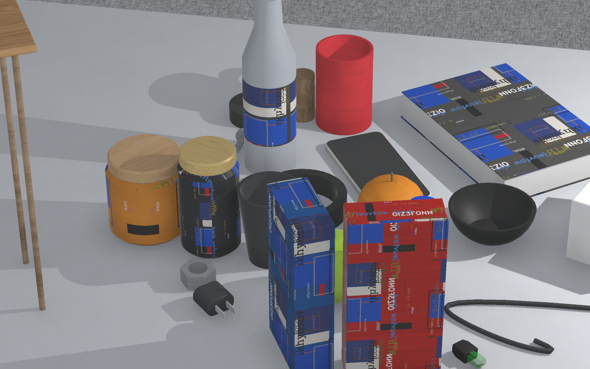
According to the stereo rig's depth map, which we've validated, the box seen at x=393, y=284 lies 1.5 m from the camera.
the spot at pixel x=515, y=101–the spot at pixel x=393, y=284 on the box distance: 0.5 m
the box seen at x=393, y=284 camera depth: 1.5 m
